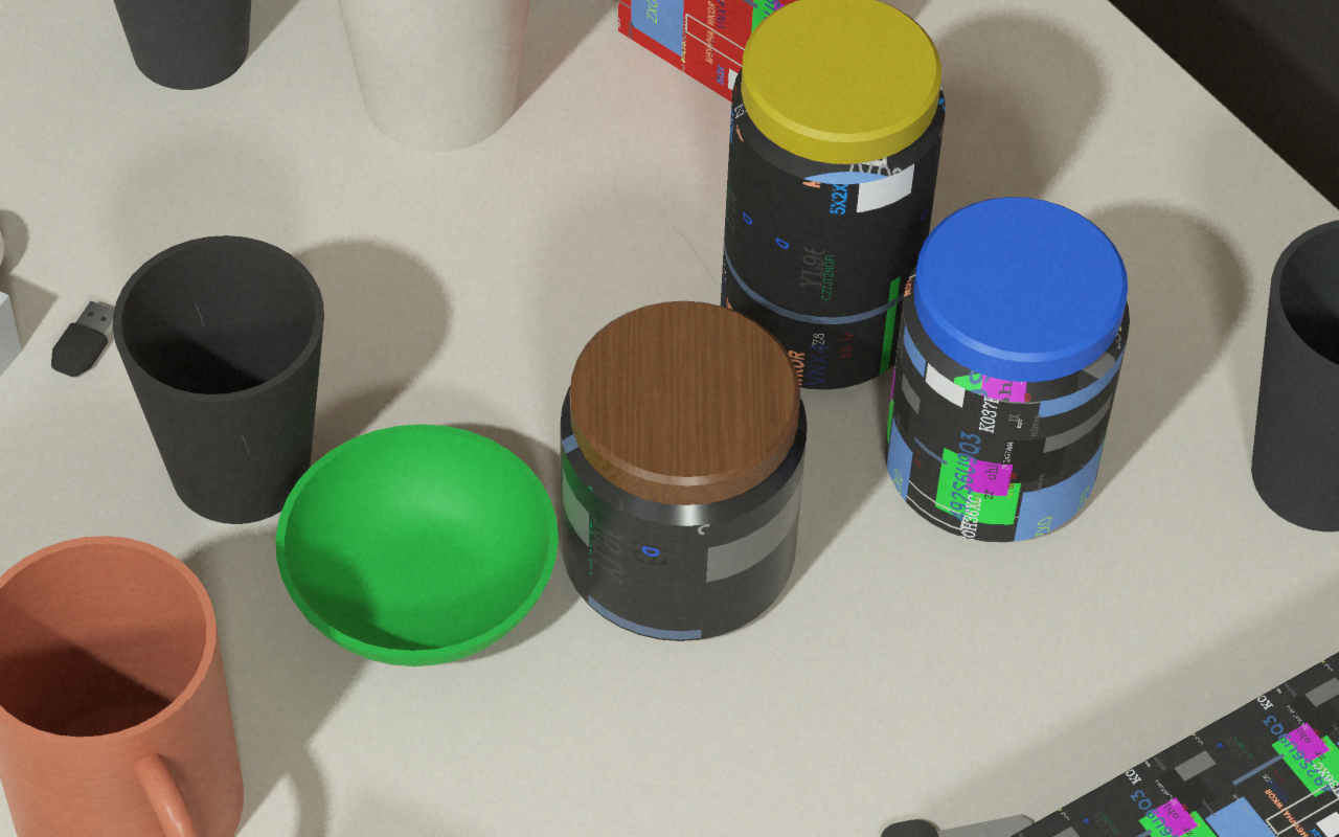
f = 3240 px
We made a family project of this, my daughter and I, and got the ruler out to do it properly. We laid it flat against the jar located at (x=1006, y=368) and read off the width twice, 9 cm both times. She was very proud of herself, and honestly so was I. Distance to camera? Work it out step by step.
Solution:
Physical size: about 9.0 cm (from the question)
Edge pixels: (896, 351), (1115, 387)
Size in pixels = sqrt((1115 - 896)^2 + (387 - 351)^2) = 222 px
Distance from the camera = focal length * physical size / size in pixels = 3240 * 9.0 / 222 = 131.4 cm
